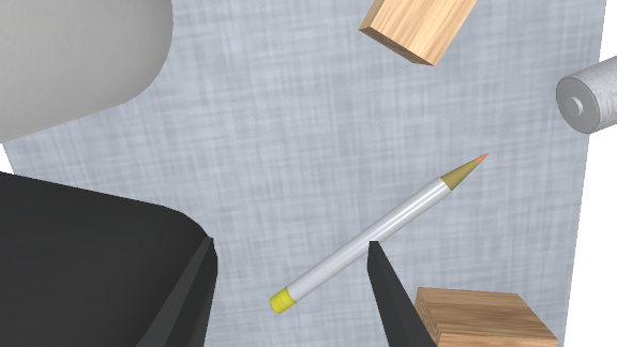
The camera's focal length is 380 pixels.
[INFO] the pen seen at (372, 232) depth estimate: 146 millimetres
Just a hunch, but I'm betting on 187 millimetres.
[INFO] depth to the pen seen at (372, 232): 146 millimetres
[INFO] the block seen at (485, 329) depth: 141 millimetres
